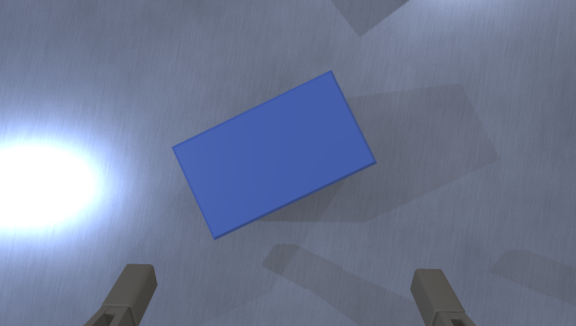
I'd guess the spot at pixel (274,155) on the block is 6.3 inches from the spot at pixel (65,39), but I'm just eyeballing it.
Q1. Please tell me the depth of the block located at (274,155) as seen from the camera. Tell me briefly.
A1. 4.5 inches from the camera.

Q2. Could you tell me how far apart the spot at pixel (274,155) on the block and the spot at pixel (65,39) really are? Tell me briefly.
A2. That's roughly 5.6 inches.

